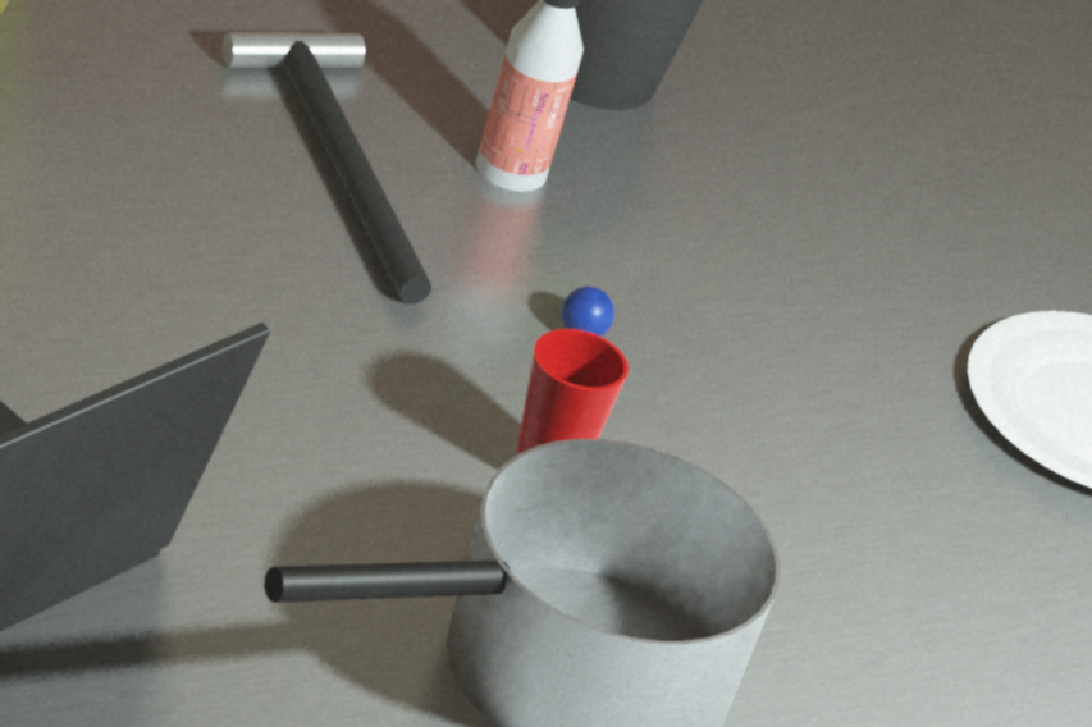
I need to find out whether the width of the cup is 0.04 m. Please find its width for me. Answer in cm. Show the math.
Distance ≈ 249.0 cm
Edges: (528, 389), (614, 403)
Apparent size = sqrt((614 - 528)^2 + (403 - 389)^2) = 87 px
Focal length ≈ 3620 px
True size = distance * apparent size / focal length = 249.0 * 87 / 3620 = 6.0 cm
